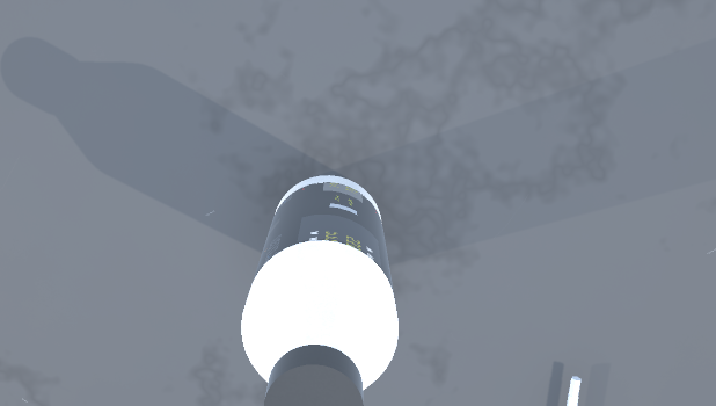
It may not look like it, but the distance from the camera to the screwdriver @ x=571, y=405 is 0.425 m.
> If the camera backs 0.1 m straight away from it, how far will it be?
0.525 m
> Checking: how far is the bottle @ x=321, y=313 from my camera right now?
About 0.253 m
